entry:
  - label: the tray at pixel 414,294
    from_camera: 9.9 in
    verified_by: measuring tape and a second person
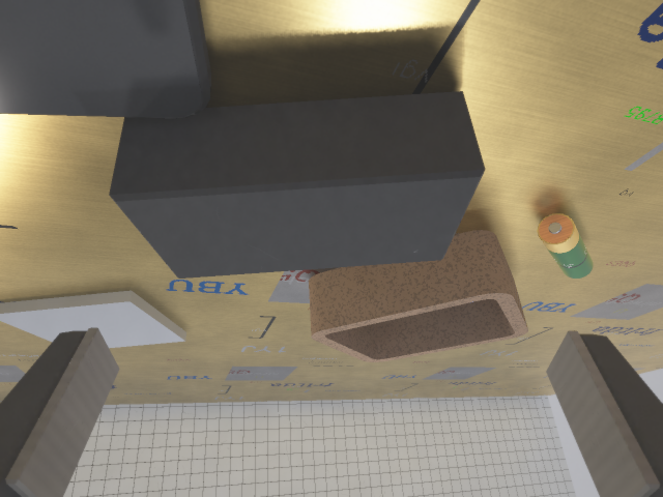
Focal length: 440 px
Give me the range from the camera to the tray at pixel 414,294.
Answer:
9.9 in
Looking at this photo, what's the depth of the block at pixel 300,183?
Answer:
Around 5.4 in
